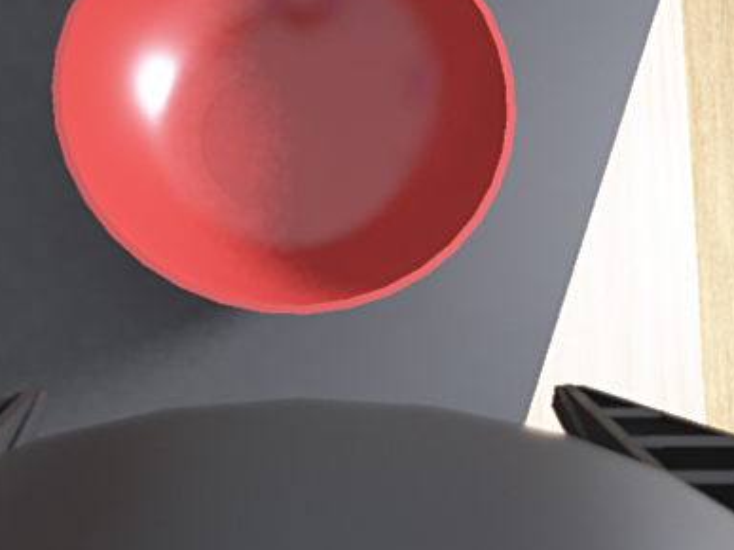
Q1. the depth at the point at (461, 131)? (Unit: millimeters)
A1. 298

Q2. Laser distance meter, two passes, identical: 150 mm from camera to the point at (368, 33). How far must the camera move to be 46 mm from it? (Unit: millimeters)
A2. 104

